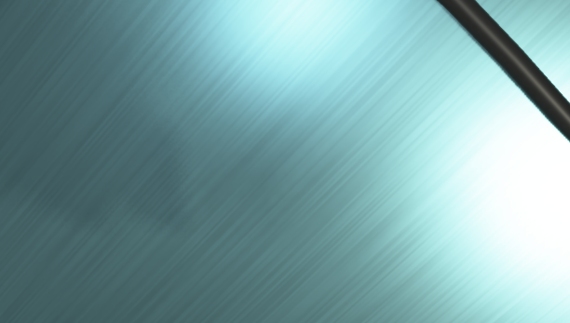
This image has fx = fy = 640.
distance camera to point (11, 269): 152 mm
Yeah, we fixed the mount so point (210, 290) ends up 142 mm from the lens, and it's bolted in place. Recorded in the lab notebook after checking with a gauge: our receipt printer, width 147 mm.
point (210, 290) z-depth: 142 mm
